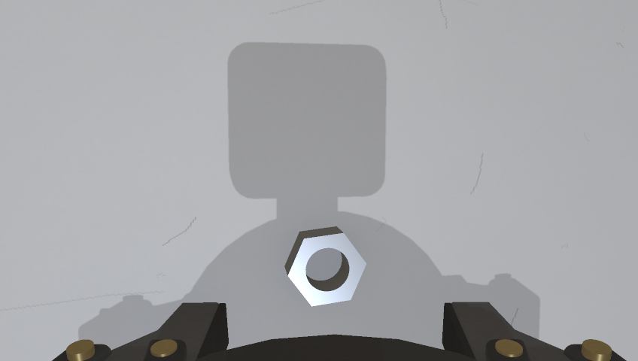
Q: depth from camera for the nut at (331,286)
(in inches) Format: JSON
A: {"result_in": 4.7}
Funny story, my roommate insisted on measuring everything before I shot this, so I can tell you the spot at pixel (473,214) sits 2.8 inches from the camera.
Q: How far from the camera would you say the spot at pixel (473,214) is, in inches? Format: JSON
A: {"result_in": 2.8}
